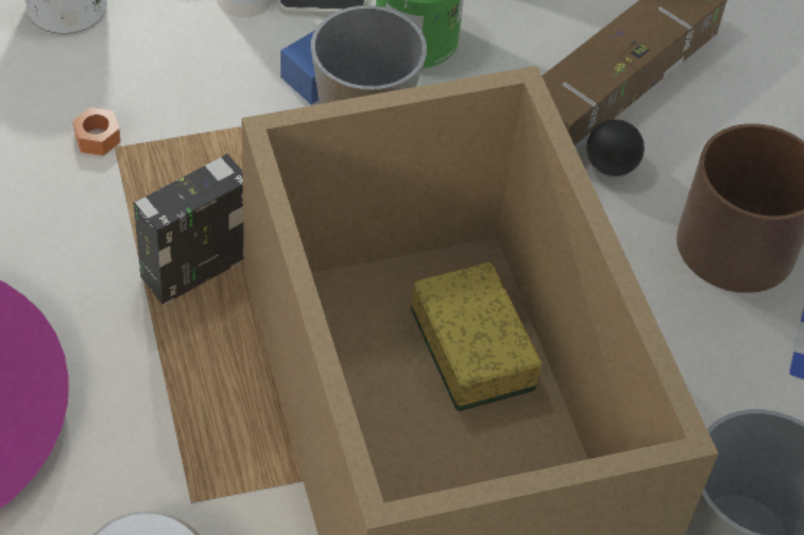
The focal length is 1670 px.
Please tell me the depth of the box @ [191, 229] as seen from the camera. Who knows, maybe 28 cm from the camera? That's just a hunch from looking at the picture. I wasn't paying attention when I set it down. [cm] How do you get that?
Actual size ≈ 8.2 cm
Opposite edges: (139, 258), (241, 204)
Apparent size = sqrt((241 - 139)^2 + (258 - 204)^2) = 115 px
Distance = focal length * actual size / apparent size = 1670 * 8.2 / 115 = 119.1 cm
